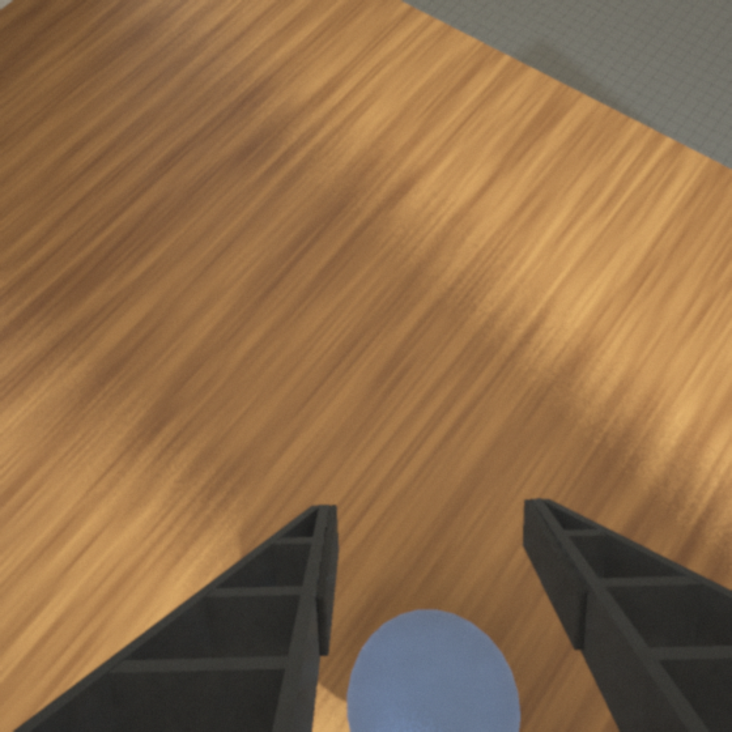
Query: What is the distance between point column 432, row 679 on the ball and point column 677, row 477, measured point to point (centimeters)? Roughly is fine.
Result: A straight line from point column 432, row 679 on the ball to point column 677, row 477 would be 14 cm long.
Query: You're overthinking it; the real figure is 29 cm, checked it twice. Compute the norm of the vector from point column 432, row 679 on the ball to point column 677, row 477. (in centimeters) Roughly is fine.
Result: Measured point to point, point column 432, row 679 on the ball and point column 677, row 477 are 29 cm apart.
